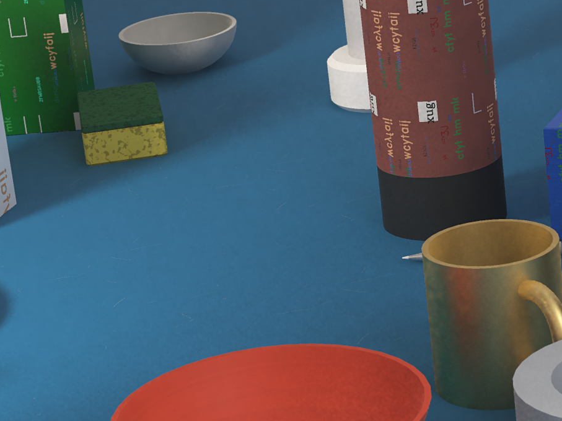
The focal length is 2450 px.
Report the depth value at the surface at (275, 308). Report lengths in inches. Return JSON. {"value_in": 54.5}
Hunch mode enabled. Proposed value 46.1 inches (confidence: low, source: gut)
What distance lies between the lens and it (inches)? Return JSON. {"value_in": 54.5}
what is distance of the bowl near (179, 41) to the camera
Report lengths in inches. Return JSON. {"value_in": 75.3}
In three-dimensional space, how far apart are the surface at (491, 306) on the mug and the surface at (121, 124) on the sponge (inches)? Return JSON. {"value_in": 20.5}
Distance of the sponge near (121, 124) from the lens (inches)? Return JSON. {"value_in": 65.5}
